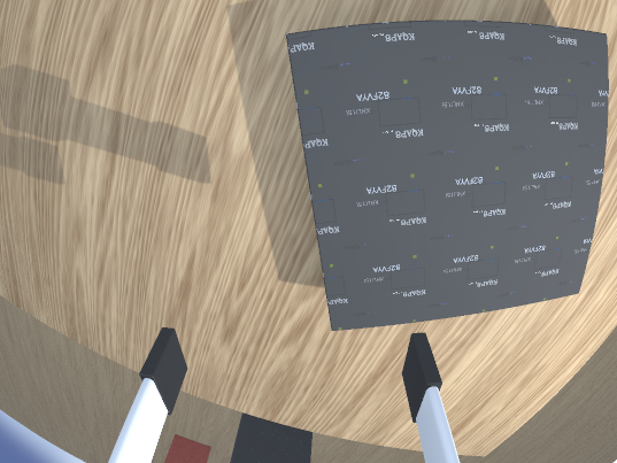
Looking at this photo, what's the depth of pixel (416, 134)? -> ~17.6 centimetres
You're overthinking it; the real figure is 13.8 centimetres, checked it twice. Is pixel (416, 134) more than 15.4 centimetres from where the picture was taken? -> nope
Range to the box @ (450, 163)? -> ~14.2 centimetres
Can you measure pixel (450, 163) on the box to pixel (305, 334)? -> ~15.8 centimetres
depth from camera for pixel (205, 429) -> ~157.1 centimetres
